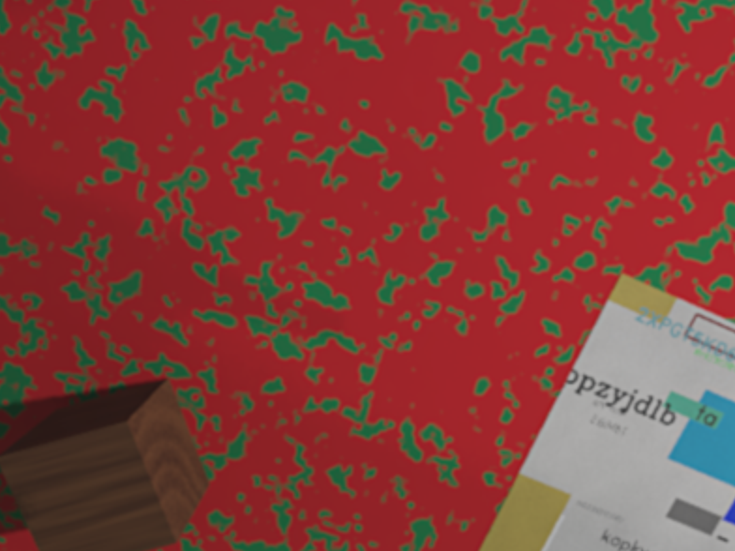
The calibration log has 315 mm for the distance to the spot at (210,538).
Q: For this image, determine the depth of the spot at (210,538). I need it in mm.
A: 315 mm
